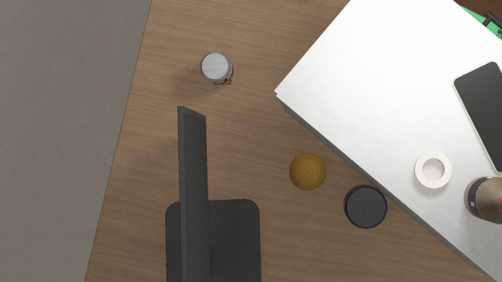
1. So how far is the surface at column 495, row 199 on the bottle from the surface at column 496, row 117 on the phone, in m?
0.21 meters
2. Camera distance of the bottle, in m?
1.33 meters
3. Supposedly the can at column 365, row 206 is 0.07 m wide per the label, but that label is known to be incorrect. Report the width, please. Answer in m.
0.08 meters
